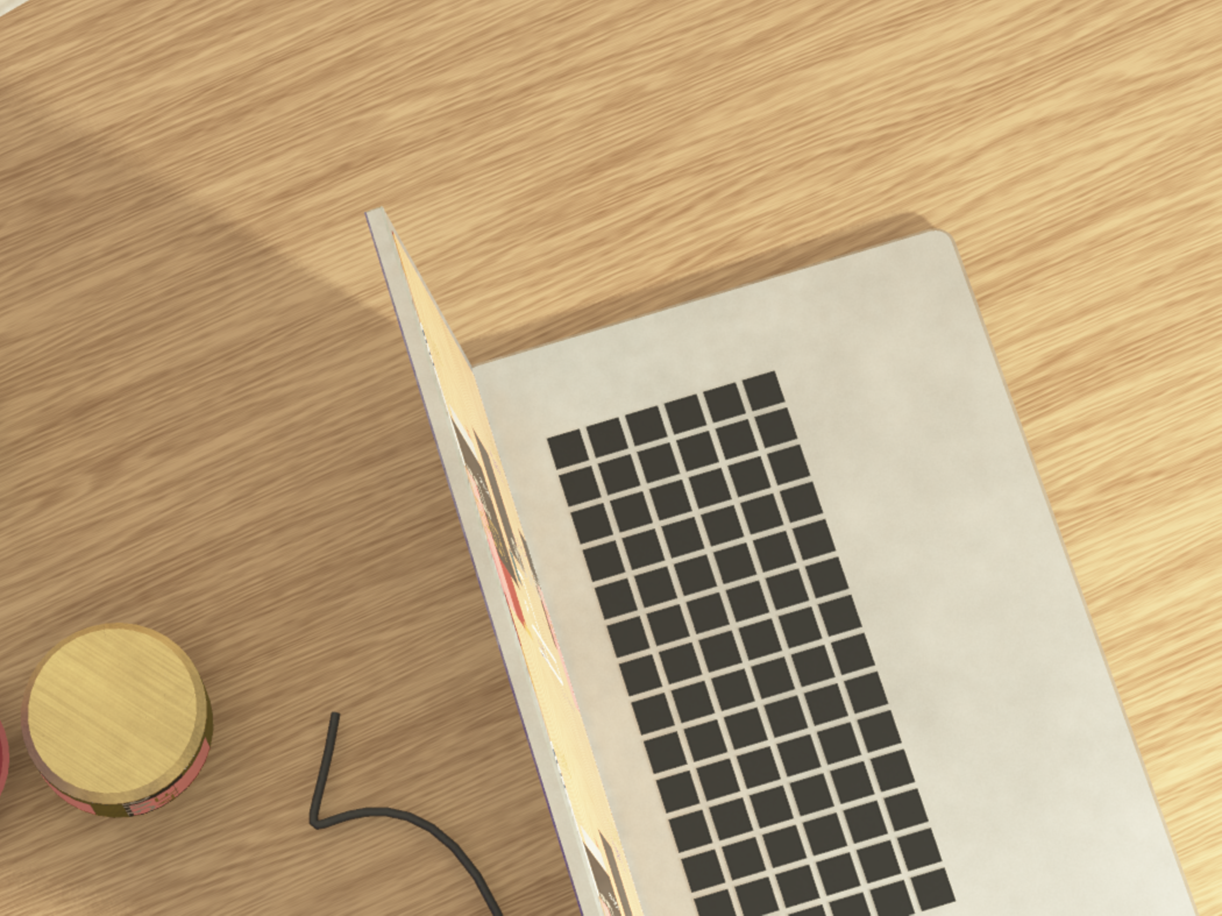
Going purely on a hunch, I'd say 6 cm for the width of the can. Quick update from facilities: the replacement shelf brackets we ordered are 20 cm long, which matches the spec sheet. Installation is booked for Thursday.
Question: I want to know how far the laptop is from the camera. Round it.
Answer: 183 cm

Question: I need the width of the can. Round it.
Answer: 8 cm

